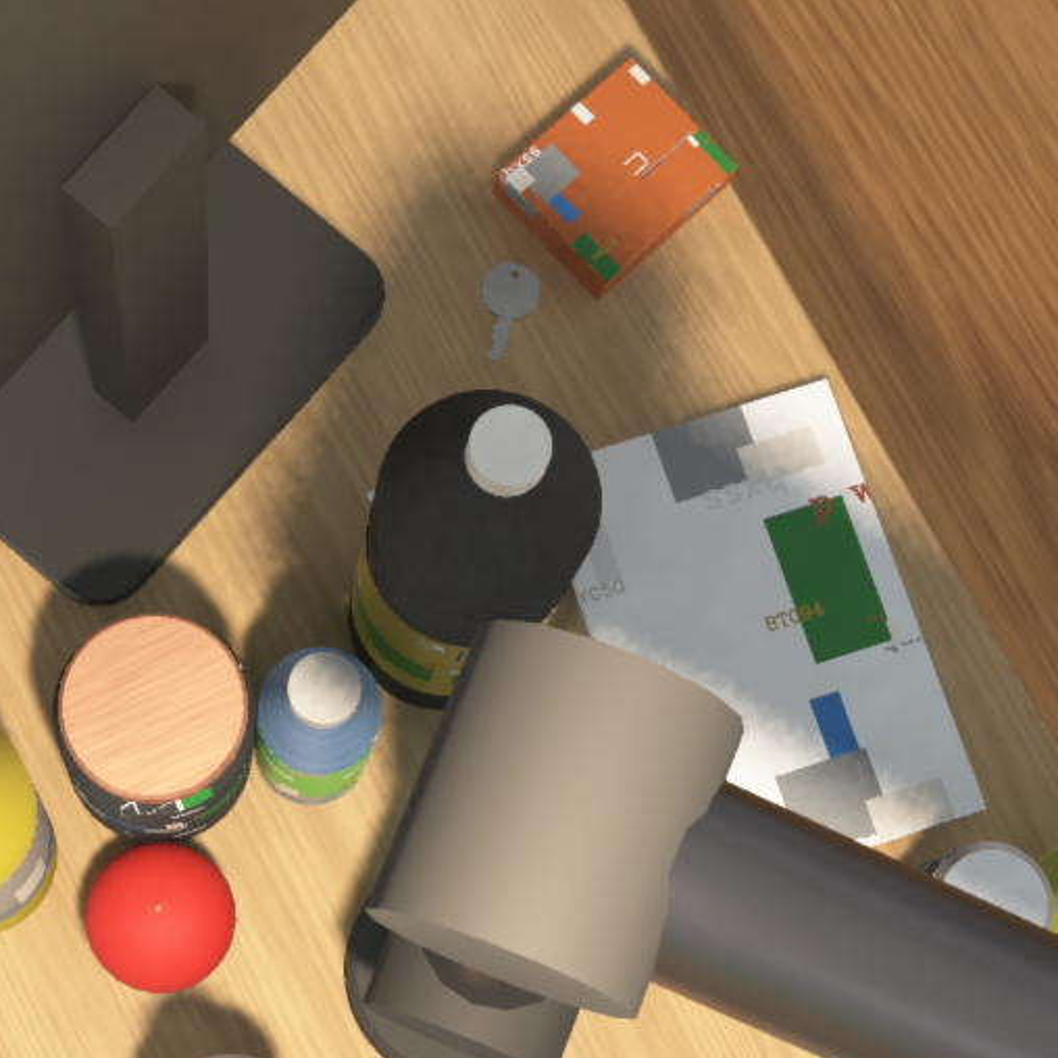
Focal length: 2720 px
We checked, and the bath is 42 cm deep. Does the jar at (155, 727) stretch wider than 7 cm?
Yes.

